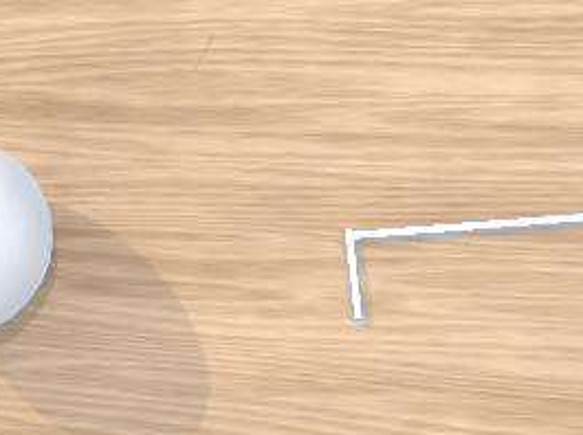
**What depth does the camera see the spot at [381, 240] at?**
approx. 9.4in

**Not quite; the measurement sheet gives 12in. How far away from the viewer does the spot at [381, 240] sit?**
12in

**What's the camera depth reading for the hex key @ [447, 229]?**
approx. 11.8in

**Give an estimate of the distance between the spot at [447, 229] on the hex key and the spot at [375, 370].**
approx. 2.3in

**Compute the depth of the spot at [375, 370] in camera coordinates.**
approx. 11.9in

